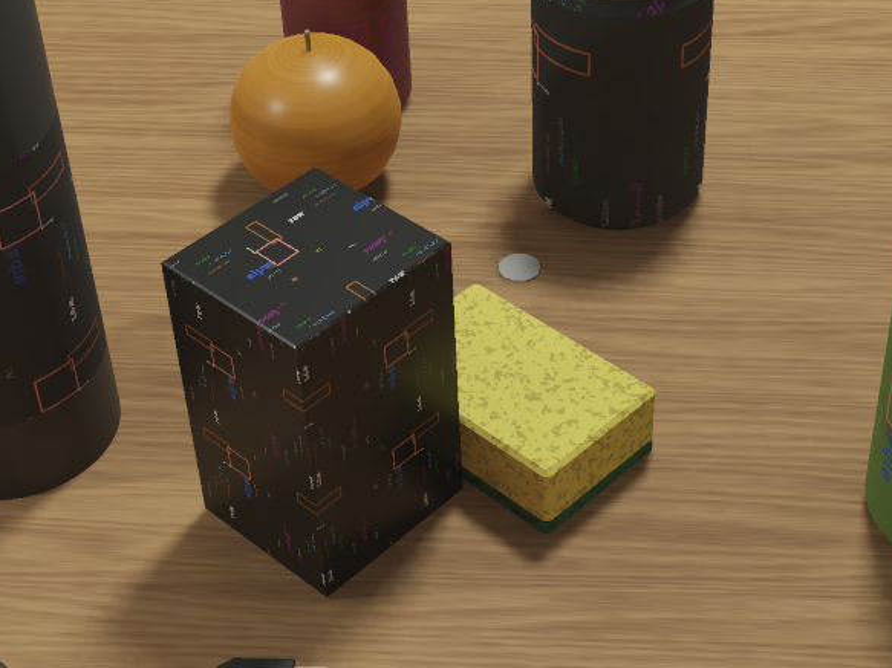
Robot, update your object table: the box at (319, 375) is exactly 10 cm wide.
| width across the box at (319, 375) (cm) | 10 |
